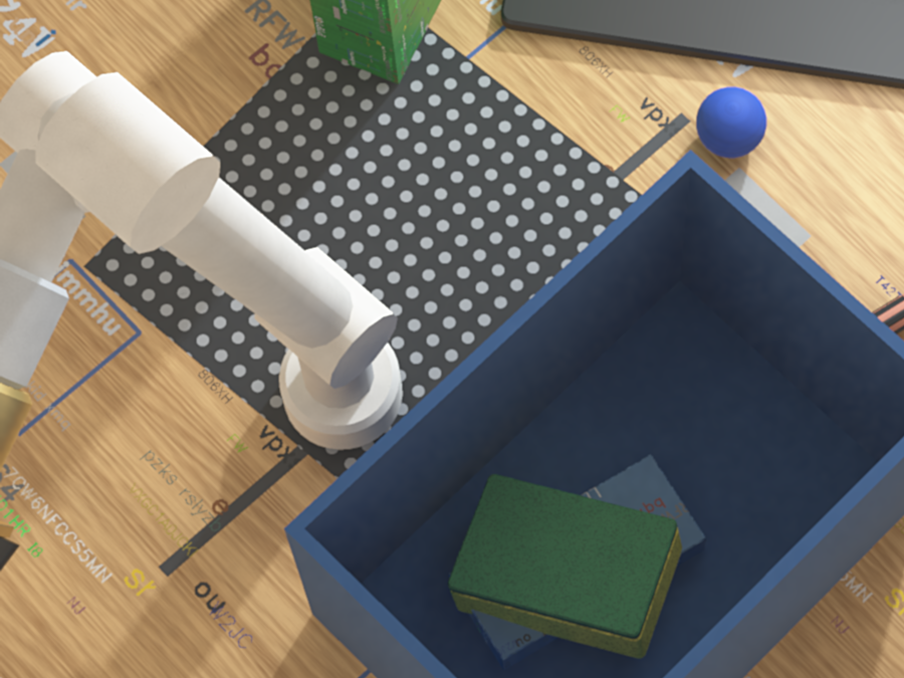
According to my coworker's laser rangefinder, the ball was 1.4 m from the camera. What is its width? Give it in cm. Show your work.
Depth ≈ 140.0 cm (your figure)
Edge pixels: (696, 122), (766, 122)
Span in pixels = 766 - 696 = 70 px
Focal length ≈ 2840 px
Real span = depth × span in pixels / focal length = 140.0 × 70 / 2840 = 3.5 cm
